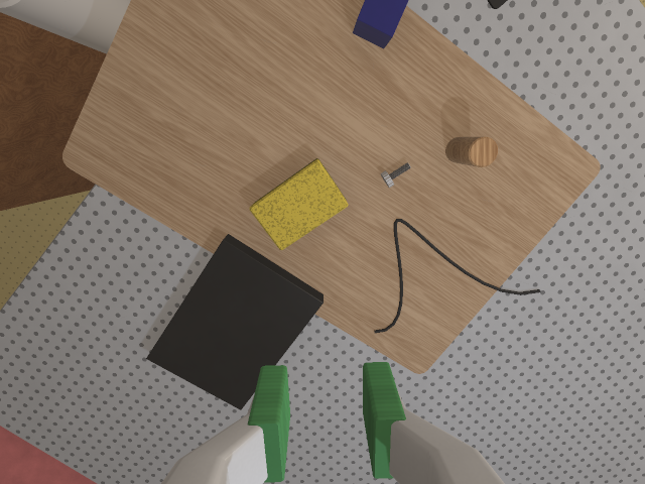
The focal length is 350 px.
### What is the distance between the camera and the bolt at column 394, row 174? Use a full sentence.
The depth of the bolt at column 394, row 174 is 396 millimeters.

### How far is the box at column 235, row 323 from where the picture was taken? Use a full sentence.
The range from the camera to the box at column 235, row 323 is 432 millimeters.

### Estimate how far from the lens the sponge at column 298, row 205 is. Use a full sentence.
The distance from the camera to the sponge at column 298, row 205 is 384 millimeters.

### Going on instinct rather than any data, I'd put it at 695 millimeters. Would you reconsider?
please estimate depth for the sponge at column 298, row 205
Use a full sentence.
The distance between the lens and the sponge at column 298, row 205 is 384 millimeters.

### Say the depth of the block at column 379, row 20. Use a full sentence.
Relative to the camera, the block at column 379, row 20 sits at a depth of 323 millimeters.

